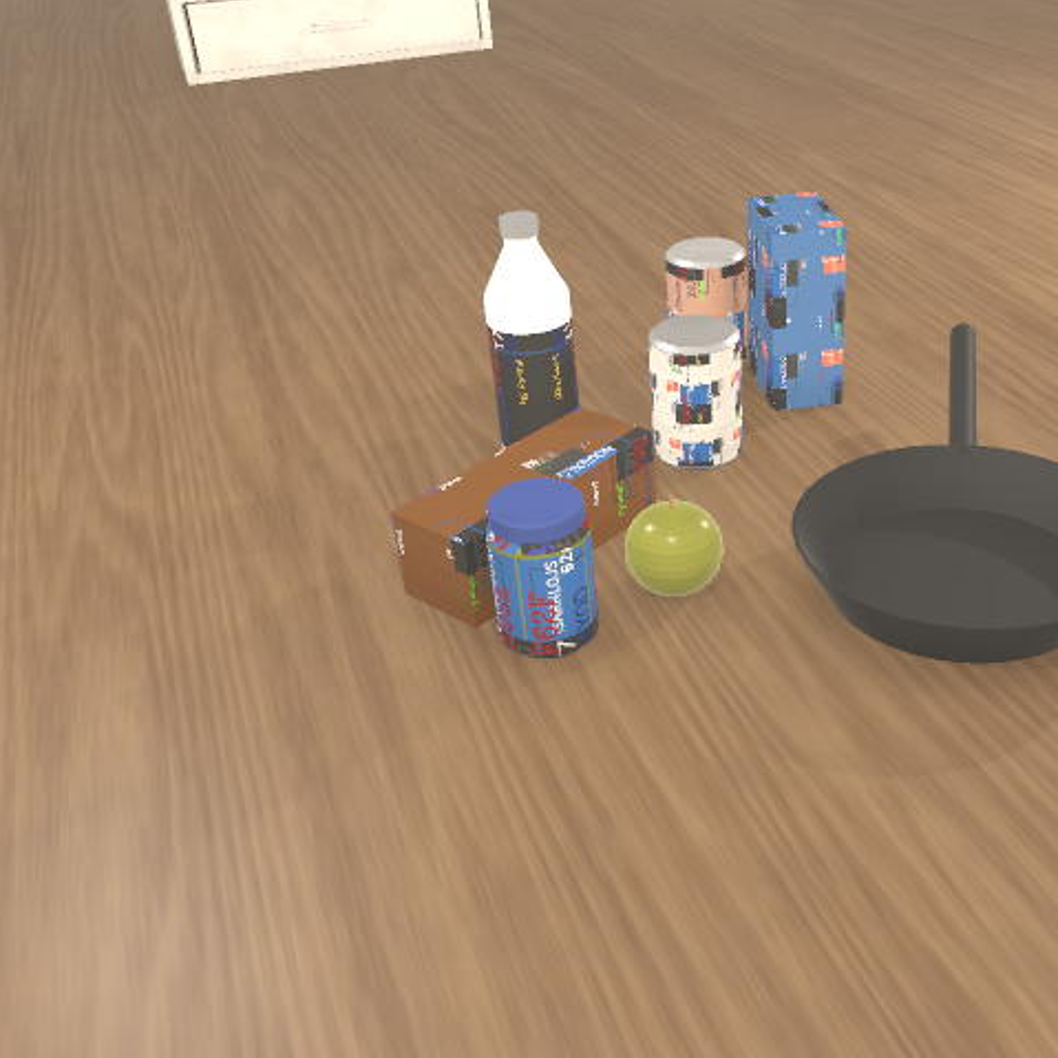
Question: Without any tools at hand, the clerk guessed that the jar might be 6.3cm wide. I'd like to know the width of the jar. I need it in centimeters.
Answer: 6.5 cm

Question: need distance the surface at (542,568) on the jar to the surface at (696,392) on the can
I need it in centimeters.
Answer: 26.9 cm

